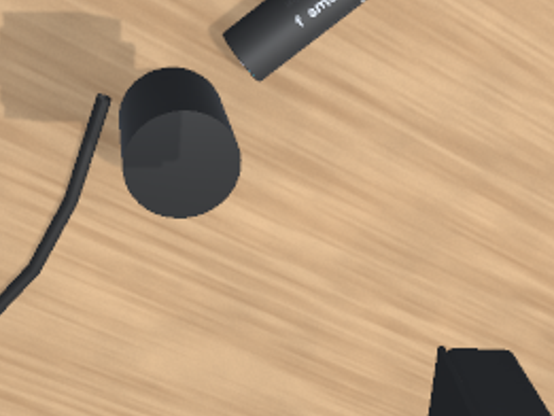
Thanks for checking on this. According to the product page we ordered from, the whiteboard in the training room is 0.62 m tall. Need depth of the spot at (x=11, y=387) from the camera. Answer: 0.296 m
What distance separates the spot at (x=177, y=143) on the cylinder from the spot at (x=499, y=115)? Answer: 0.116 m
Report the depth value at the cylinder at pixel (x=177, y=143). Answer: 0.224 m
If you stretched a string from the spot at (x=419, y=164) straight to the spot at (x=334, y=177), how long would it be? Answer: 0.029 m
